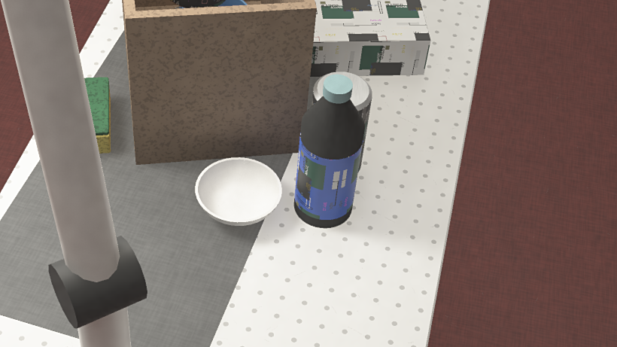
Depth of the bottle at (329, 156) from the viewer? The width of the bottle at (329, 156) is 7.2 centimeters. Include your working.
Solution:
Real size = 7.2 cm (given)
Opposite edges: (300, 146), (359, 155)
Apparent size = √((359 − 300)² + (155 − 146)²) = 60 px
Focal length ≈ 1060 px
Distance from the camera = focal length × real size ÷ apparent size = 1060 × 7.2 ÷ 60 = 127.2 cm
